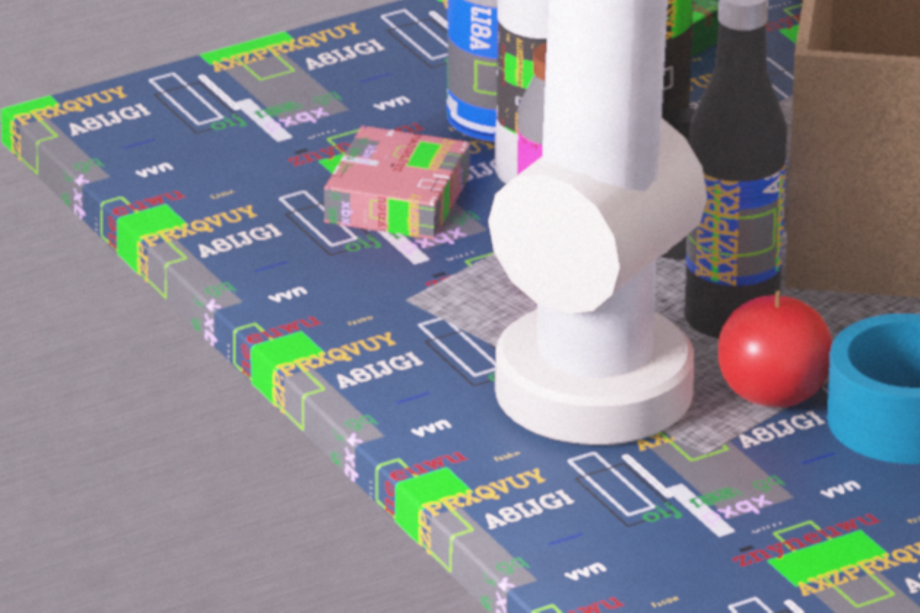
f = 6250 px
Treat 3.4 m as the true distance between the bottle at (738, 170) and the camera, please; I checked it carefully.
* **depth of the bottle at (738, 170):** 3.4 m
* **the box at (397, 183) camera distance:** 3.6 m
